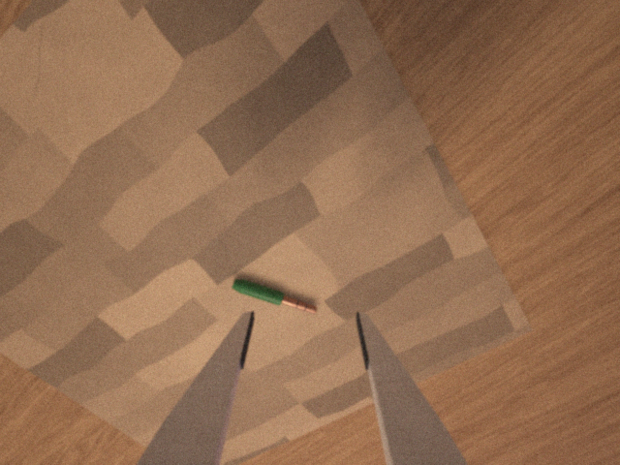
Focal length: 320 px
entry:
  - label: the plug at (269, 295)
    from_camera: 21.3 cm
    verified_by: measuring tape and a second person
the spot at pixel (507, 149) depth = 18.2 cm
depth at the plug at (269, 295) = 21.3 cm
